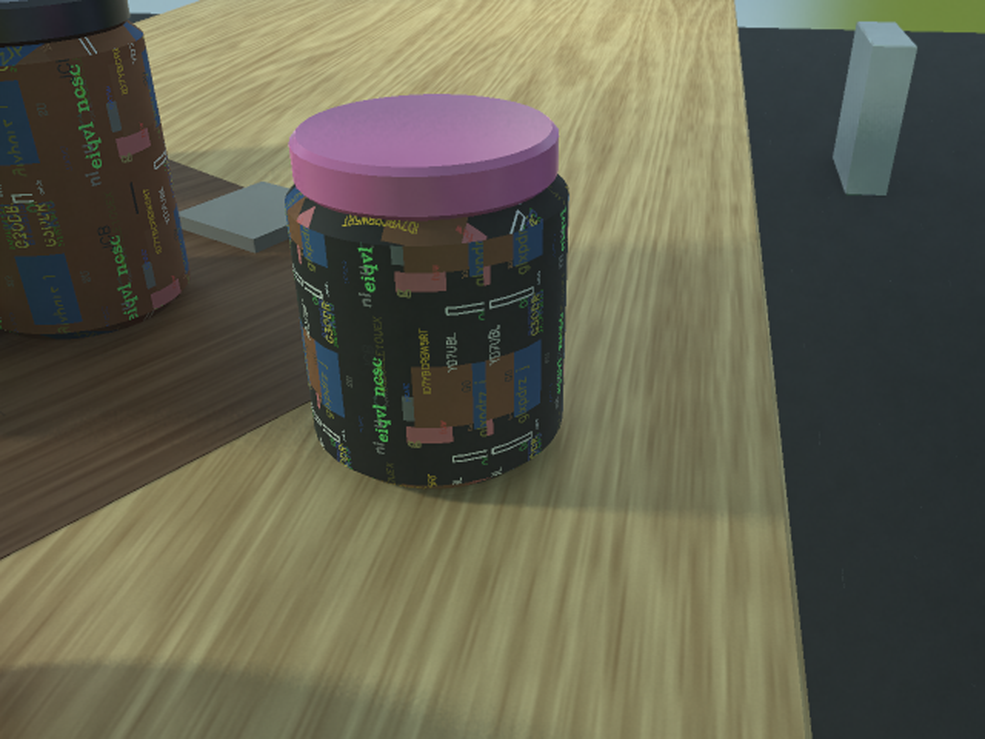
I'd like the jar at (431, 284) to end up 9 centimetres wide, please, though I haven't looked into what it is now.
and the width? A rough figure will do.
I'd estimate 8 centimetres.
